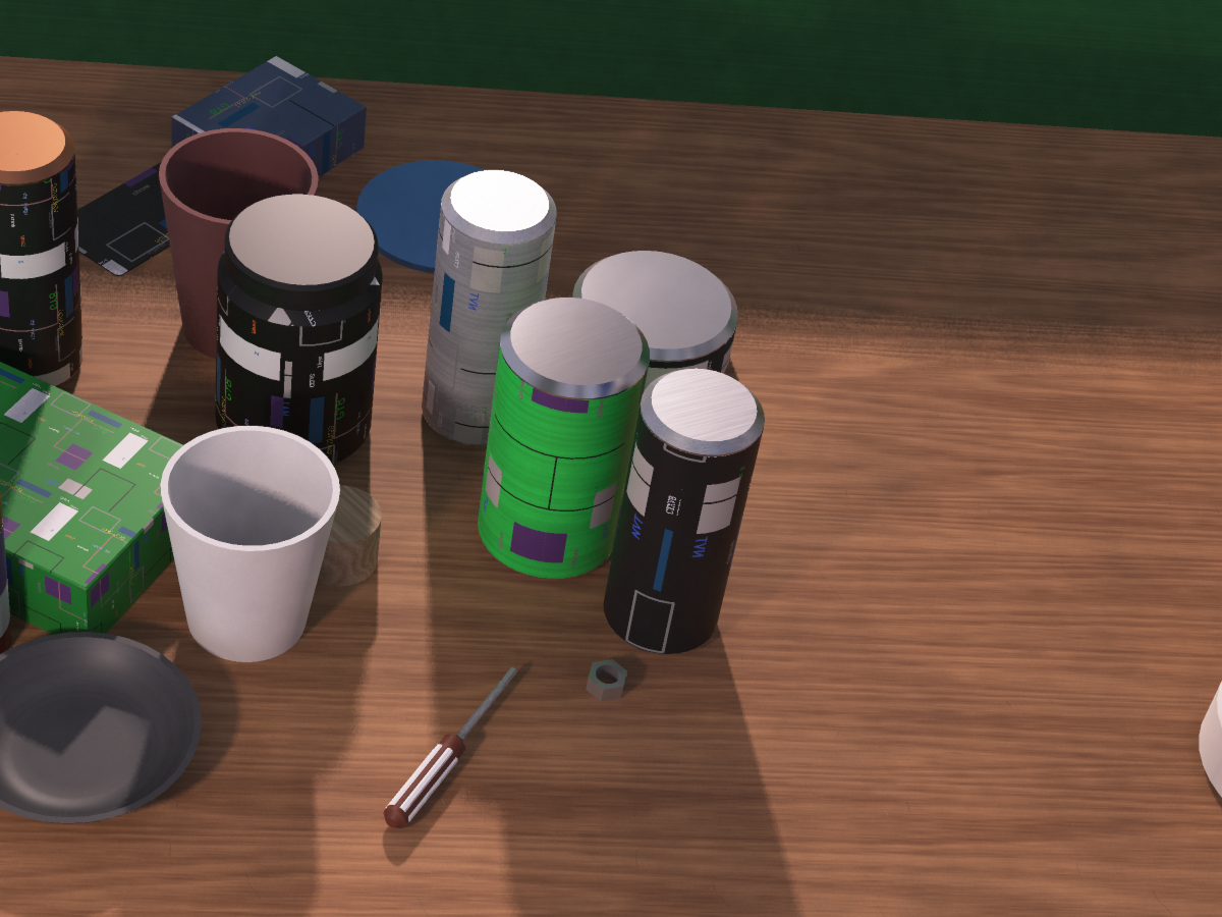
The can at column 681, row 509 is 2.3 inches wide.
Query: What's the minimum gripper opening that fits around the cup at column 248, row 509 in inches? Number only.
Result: 3
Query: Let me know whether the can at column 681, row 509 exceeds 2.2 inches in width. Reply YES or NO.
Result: YES
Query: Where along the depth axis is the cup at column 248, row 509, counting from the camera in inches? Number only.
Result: 45.4
